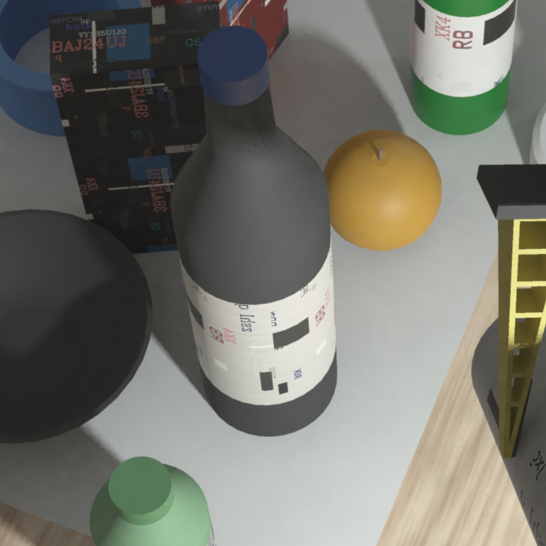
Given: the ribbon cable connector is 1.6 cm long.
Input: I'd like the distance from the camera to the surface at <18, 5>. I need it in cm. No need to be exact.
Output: Somewhere near 115 cm.
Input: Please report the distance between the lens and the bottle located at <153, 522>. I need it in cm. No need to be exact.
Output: Around 88 cm.
